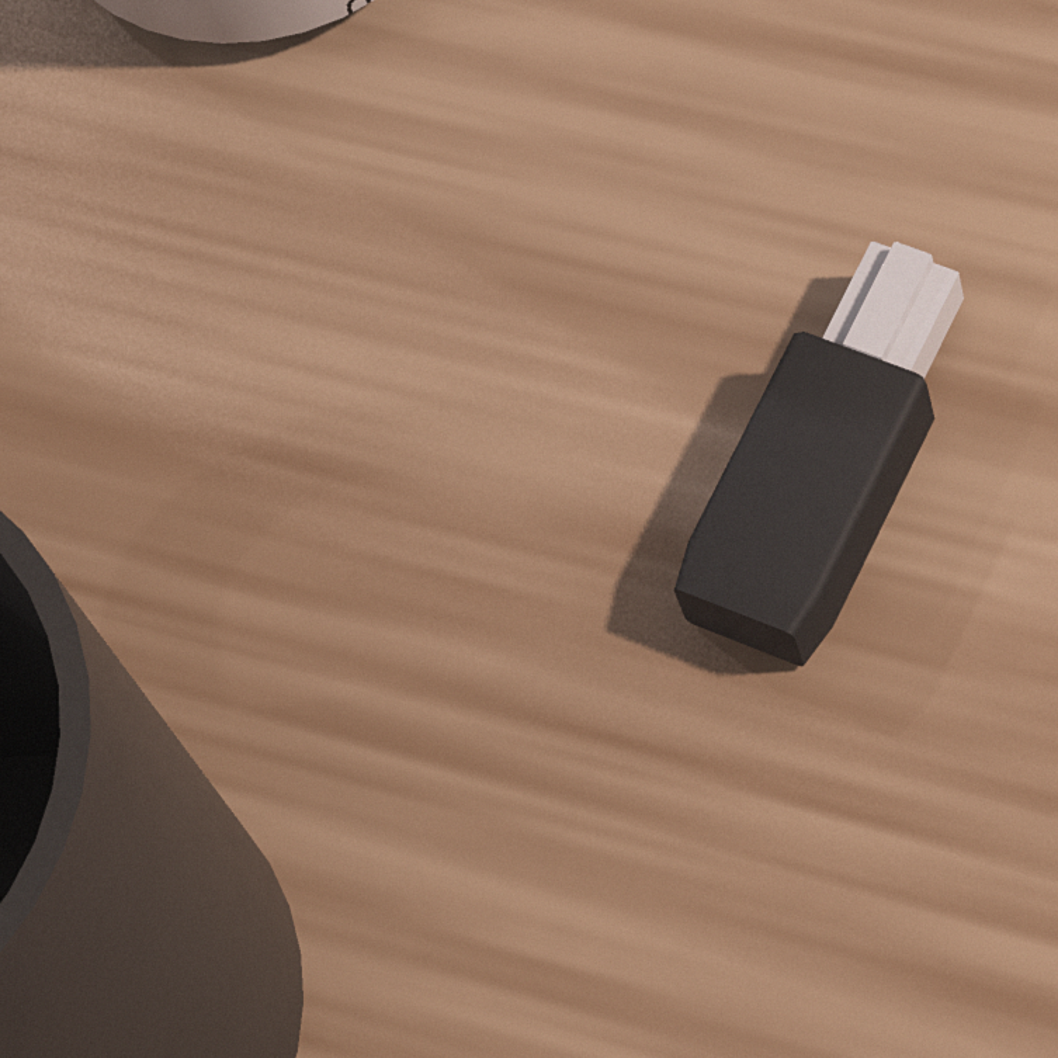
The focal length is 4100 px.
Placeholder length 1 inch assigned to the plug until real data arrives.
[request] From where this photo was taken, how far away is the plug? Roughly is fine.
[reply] About 19 inches.
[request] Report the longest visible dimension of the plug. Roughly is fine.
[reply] About 2 inches.
